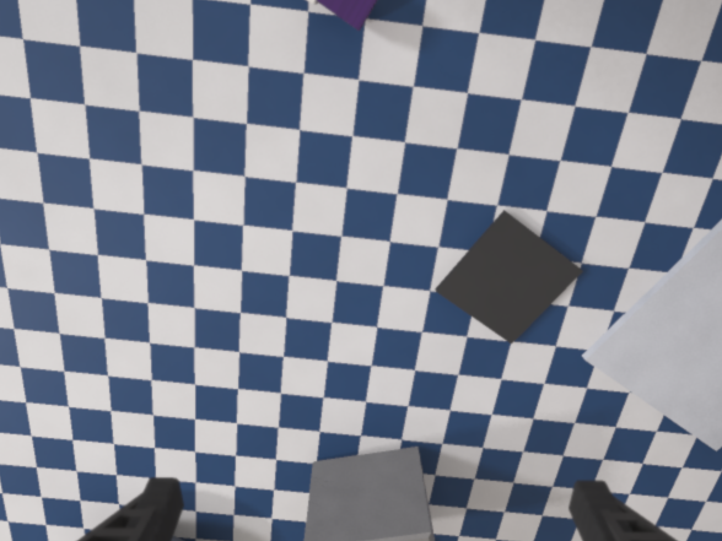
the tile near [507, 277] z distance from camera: 9 in
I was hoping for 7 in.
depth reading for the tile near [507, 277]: 9 in
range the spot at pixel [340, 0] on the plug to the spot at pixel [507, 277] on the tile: 5 in
